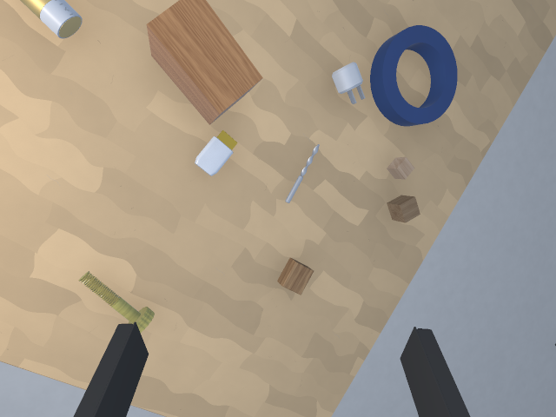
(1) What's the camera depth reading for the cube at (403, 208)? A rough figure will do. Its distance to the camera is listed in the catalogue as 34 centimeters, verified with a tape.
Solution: 34 centimeters
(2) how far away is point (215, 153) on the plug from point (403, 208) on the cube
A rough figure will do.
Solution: 21 centimeters
